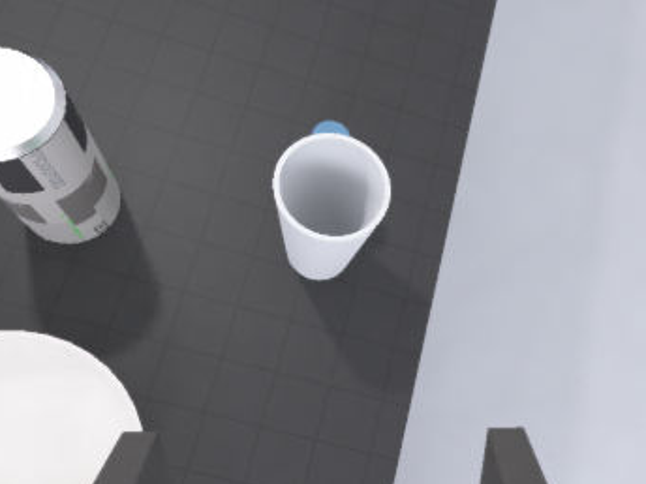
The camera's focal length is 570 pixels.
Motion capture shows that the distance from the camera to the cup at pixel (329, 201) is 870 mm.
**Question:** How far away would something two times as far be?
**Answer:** 1740 mm

